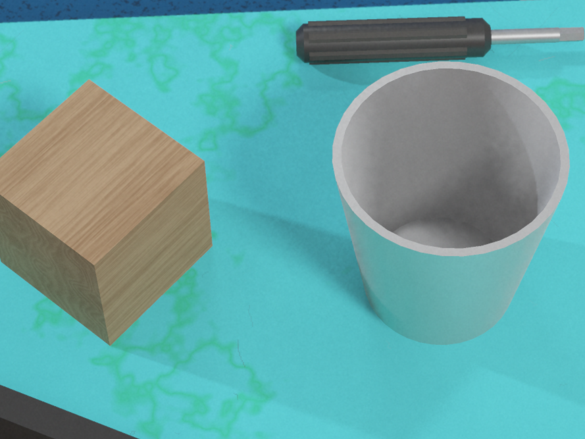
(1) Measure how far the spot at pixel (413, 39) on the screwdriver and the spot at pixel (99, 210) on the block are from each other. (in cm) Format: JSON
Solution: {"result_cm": 16.1}
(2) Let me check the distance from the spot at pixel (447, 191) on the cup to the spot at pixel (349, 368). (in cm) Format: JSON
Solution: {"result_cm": 7.6}
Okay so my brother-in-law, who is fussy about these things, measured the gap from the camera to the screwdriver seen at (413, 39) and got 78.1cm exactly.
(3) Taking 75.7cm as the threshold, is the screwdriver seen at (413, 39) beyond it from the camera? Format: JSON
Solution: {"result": true}
